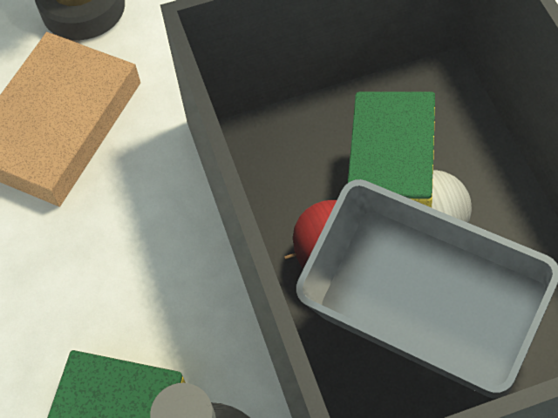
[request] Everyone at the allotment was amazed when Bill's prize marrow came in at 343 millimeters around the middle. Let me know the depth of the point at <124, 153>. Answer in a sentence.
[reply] I'd estimate 849 millimeters.
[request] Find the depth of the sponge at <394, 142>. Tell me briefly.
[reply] Estimated at 735 millimeters.
